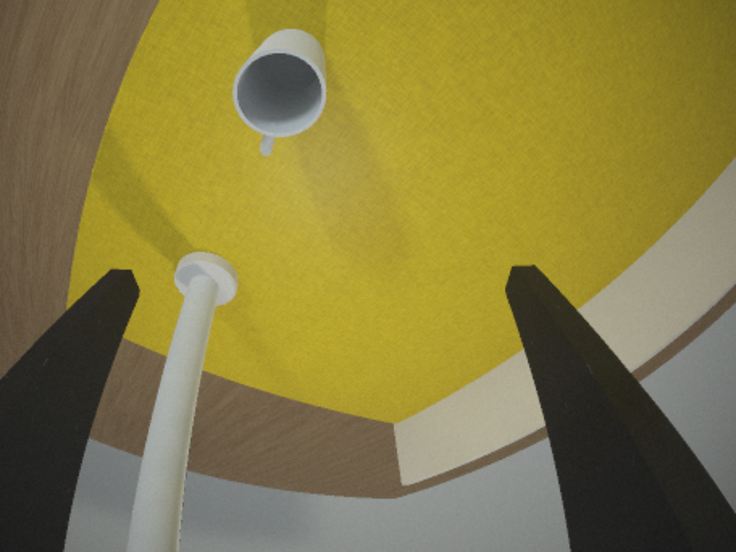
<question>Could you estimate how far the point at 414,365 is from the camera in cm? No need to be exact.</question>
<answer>70cm</answer>
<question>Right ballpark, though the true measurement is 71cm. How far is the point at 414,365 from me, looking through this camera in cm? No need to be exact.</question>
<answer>71cm</answer>
